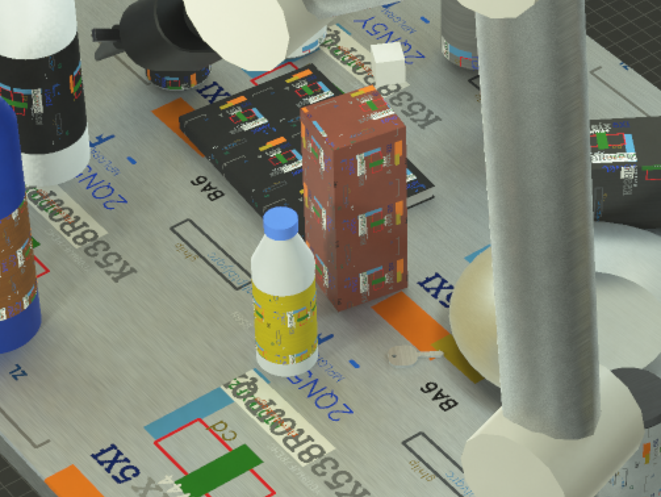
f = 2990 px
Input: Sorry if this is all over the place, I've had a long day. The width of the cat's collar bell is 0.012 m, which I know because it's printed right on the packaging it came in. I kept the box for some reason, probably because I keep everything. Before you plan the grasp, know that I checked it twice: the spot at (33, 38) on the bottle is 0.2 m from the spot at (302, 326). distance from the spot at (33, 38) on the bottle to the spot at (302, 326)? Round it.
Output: 0.2 m
